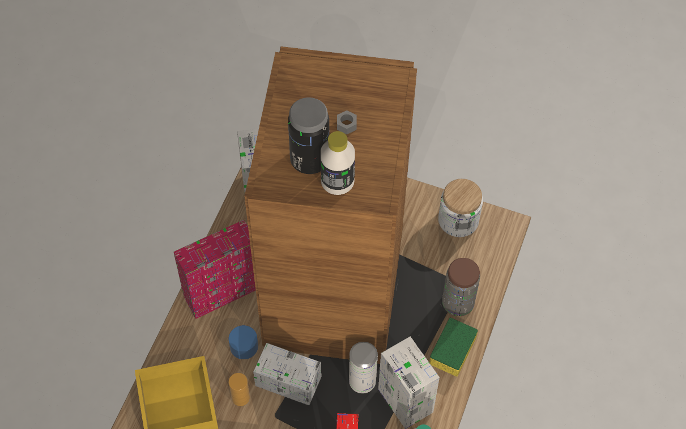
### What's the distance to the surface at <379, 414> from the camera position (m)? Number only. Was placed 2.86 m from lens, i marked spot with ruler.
2.86

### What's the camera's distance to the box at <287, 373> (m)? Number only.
2.82

